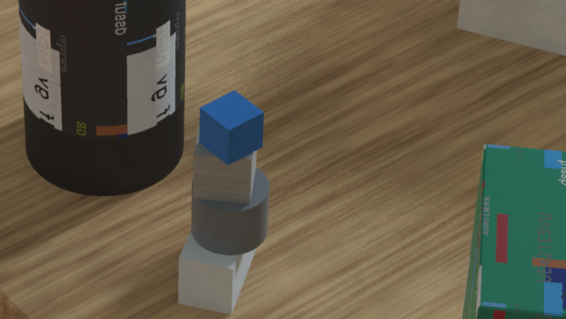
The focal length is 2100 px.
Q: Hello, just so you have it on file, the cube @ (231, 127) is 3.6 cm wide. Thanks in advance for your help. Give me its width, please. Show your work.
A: Actual size = 3.6 cm (your figure)
There's nothing to calculate: the width is 3.6 cm.
